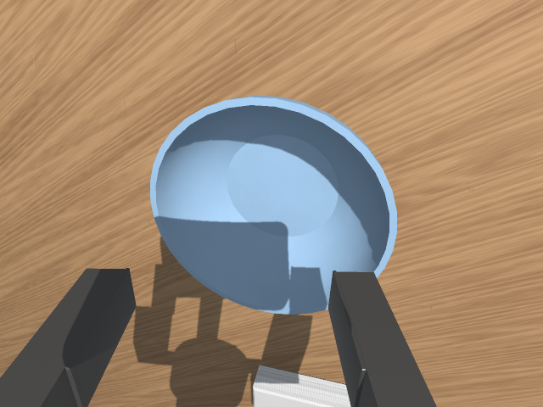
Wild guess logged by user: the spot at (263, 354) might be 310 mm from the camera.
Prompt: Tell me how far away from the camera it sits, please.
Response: That's 269 mm.

